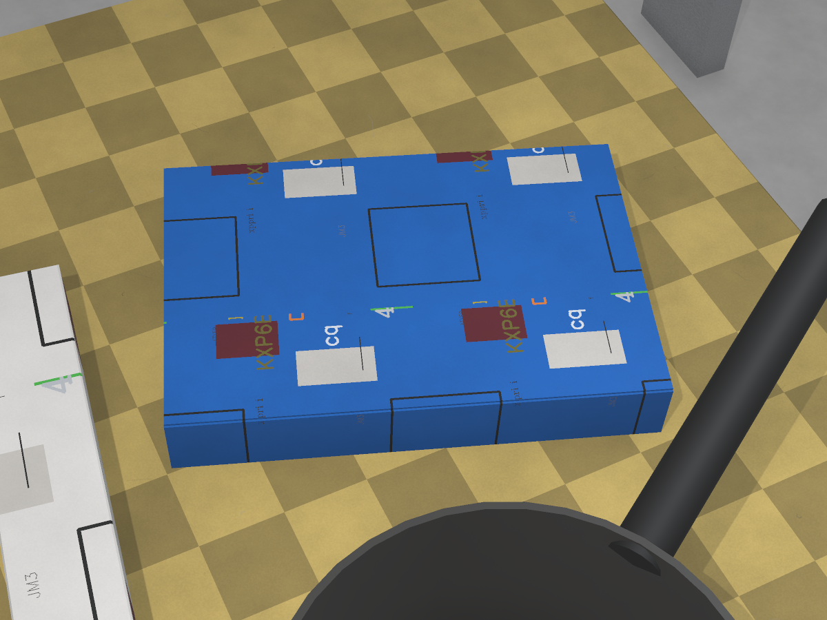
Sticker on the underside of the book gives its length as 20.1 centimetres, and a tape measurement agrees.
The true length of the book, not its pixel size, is 20.1 centimetres.
